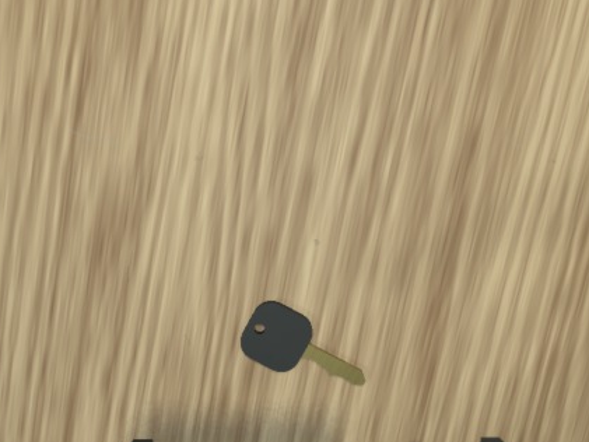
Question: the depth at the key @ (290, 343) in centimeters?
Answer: 21

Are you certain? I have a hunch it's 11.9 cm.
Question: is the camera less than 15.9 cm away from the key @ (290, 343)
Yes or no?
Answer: No

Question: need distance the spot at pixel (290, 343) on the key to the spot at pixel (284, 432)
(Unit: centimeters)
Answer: 3.9

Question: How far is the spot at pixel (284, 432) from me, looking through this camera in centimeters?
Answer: 21.8

